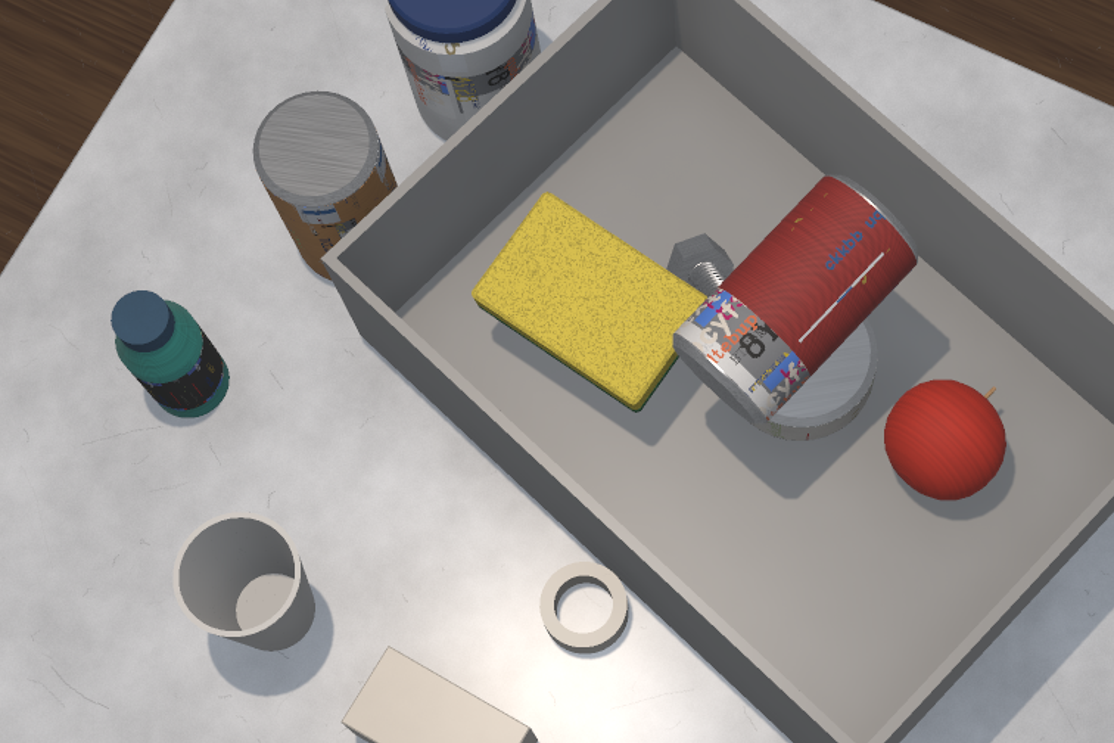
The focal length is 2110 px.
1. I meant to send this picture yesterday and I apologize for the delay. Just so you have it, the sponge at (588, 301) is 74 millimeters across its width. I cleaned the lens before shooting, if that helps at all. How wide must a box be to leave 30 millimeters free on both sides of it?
134 millimeters
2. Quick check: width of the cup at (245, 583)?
approx. 73 millimeters
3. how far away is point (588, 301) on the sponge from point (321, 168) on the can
approx. 157 millimeters
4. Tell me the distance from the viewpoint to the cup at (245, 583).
approx. 1166 millimeters
